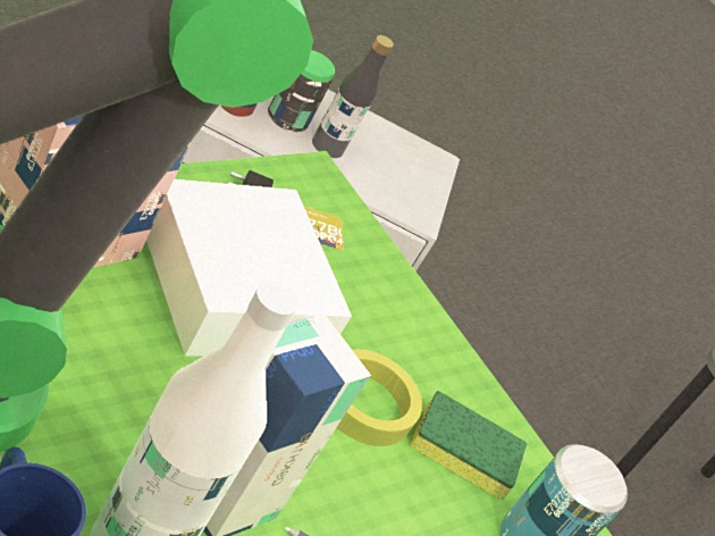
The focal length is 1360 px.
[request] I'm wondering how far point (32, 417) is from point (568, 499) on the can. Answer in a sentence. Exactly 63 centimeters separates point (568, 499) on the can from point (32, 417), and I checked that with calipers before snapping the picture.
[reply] The segment joining point (568, 499) on the can and point (32, 417) has a length of 63 centimeters.
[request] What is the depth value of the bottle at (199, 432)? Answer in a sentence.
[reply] The bottle at (199, 432) is at a depth of 127.3 centimeters.
